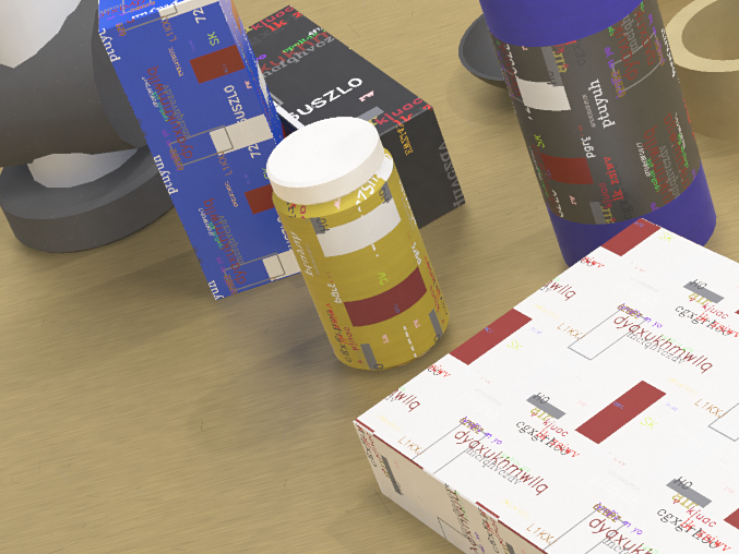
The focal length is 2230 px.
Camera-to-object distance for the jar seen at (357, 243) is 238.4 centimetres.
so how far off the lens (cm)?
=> 238.4 centimetres
